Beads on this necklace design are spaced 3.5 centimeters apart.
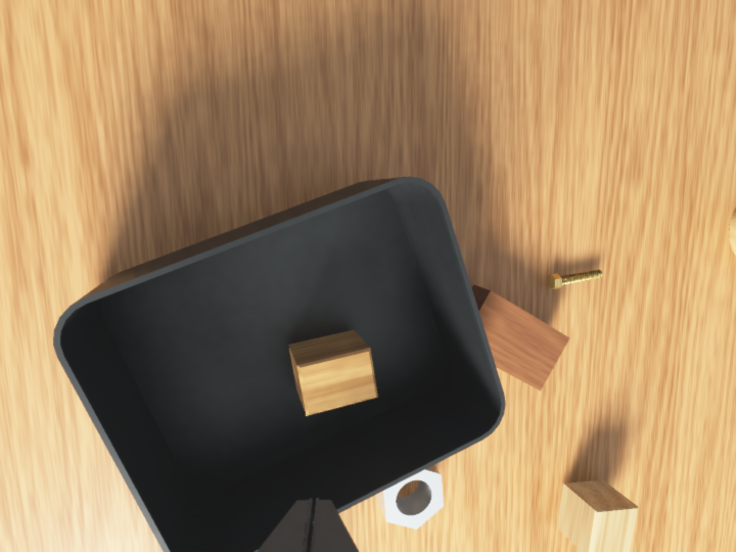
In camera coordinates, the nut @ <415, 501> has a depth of 33 centimeters.
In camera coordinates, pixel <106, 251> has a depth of 26.6 centimeters.
